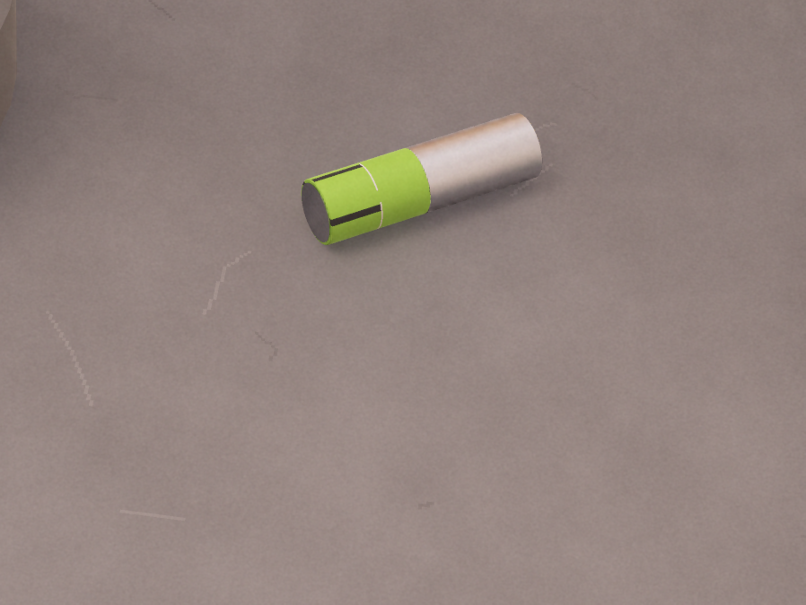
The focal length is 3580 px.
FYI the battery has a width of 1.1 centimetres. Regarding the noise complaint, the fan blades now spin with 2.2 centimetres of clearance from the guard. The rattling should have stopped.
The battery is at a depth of 58.2 centimetres.
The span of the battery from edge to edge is 1.1 centimetres.
